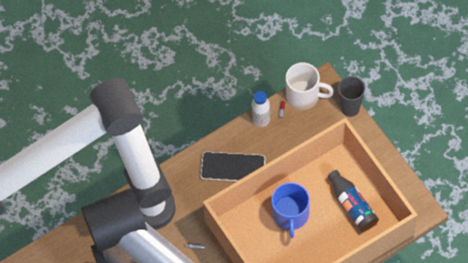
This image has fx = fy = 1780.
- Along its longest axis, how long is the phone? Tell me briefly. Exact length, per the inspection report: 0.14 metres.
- No need to estimate: it's 0.14 metres.
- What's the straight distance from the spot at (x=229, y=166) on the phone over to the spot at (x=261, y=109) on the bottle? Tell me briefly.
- Straight line: 0.17 metres.
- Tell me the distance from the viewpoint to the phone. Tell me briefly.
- Depth: 4.45 metres.
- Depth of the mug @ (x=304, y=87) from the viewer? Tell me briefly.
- It's 4.55 metres away.
